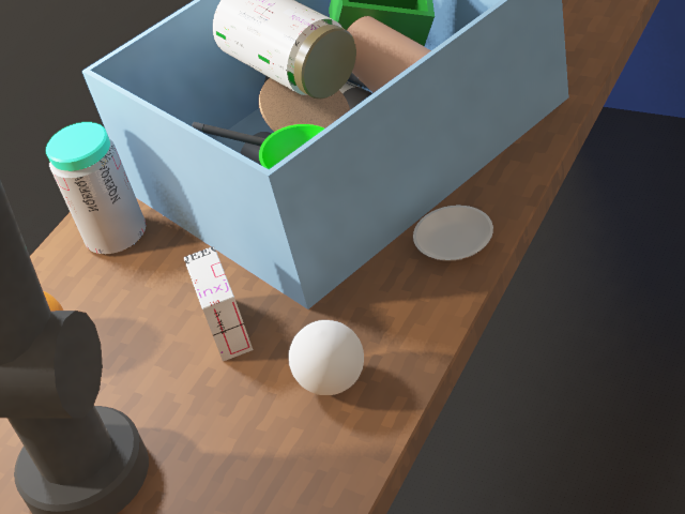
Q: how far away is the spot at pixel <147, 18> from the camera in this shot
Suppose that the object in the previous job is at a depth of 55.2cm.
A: 351.7cm from the camera.
